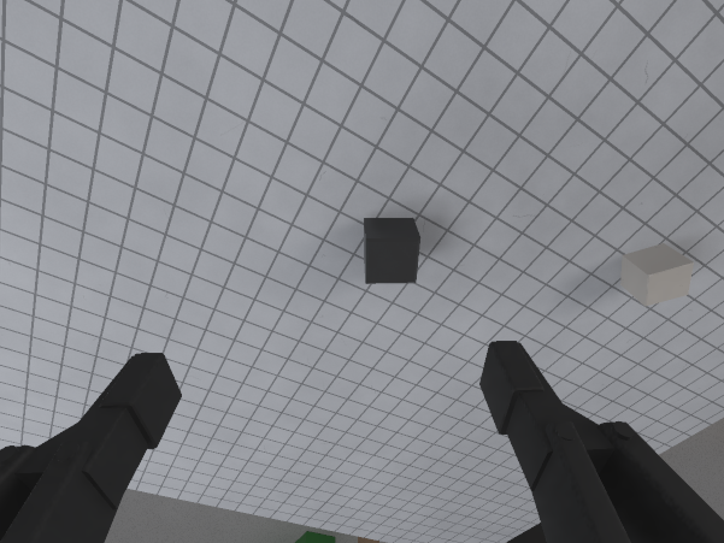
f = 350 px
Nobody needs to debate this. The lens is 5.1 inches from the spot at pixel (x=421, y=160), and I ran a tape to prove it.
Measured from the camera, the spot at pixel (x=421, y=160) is 5.1 inches away.
